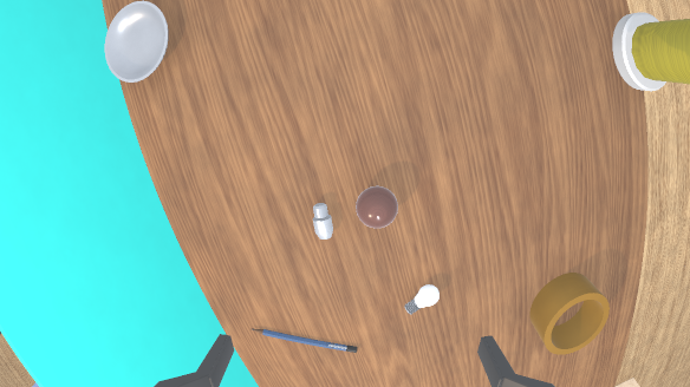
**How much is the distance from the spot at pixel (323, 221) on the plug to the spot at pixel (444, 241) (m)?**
0.13 m

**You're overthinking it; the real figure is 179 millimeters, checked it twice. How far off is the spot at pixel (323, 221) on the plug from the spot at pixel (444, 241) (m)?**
0.179 m

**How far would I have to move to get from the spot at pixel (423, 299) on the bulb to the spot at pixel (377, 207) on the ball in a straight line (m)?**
0.171 m

